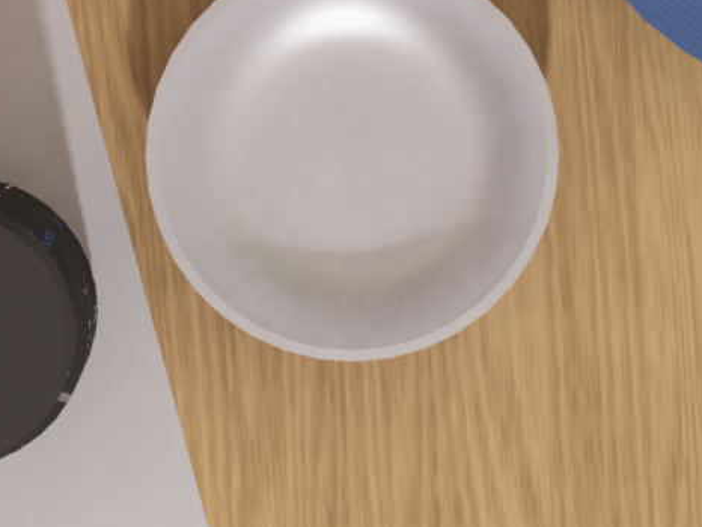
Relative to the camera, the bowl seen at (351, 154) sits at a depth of 1.2 metres.
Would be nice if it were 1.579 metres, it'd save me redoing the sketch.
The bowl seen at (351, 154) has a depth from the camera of 1.2 metres.
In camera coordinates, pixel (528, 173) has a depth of 1.189 metres.
